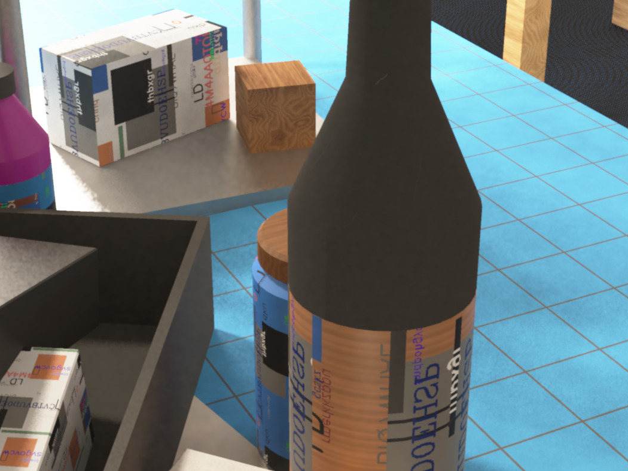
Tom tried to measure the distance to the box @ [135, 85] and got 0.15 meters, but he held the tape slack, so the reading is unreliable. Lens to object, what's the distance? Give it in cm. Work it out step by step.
True size ≈ 14.7 cm
Opposite edges: (45, 114), (228, 61)
Size in the image = √((228 − 45)² + (114 − 61)²) = 191 px
Focal length ≈ 1270 px
Distance from the camera = focal length × true size / size in the image = 1270 × 14.7 / 191 = 97.7 cm
